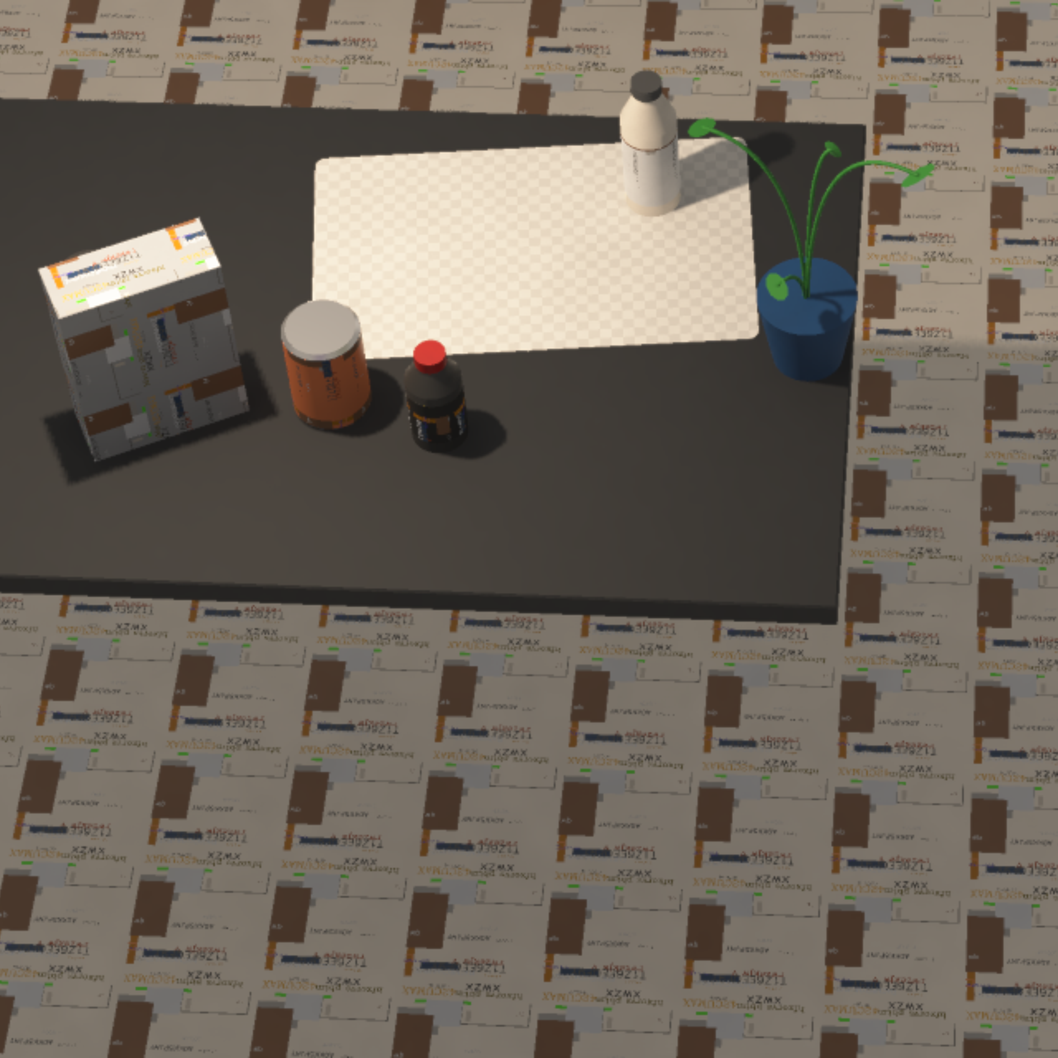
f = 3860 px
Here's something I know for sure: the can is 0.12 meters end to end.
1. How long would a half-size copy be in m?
0.06 meters.
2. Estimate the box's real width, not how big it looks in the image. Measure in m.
0.15 meters.
